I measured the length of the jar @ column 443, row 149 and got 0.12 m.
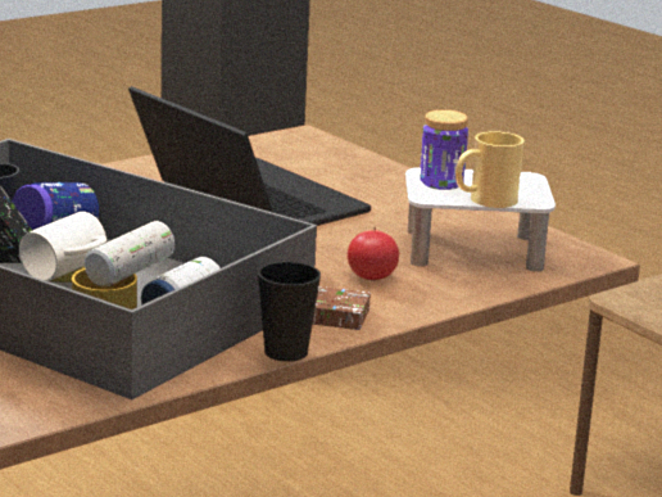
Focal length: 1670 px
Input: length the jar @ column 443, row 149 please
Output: 0.12 m
